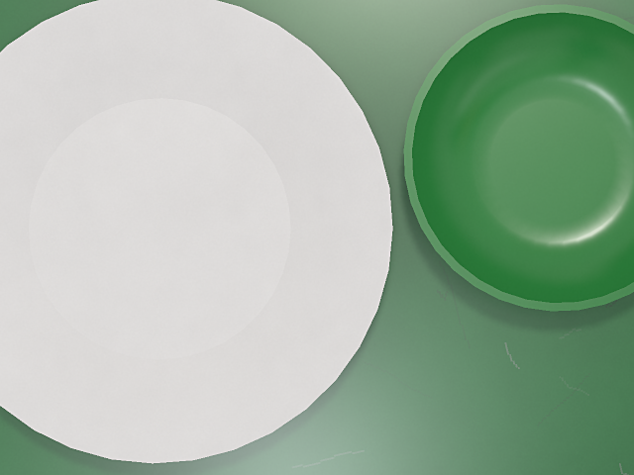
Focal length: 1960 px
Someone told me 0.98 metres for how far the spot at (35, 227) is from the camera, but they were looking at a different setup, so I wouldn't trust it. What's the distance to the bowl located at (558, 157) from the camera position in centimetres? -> About 72.8 cm.
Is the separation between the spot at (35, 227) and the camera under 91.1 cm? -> Yes.
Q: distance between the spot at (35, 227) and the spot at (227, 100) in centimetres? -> About 8.6 cm.
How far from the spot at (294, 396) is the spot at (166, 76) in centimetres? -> About 12.8 cm.
